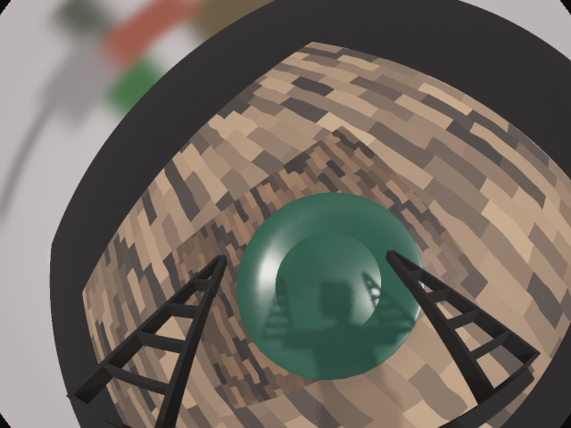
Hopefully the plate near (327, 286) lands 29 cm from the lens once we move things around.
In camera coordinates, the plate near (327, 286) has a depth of 25 cm.
